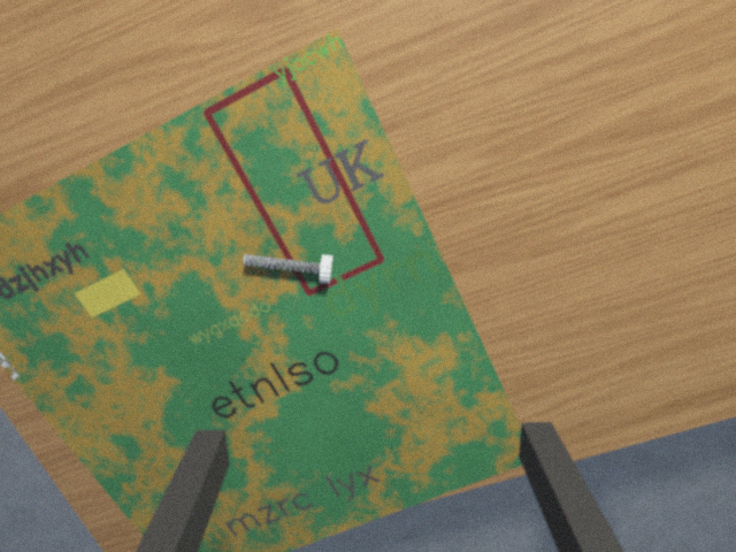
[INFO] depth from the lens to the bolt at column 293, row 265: 0.266 m
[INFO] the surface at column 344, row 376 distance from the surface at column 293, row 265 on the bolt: 0.075 m
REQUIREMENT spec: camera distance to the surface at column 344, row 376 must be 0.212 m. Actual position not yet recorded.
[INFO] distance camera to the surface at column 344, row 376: 0.298 m
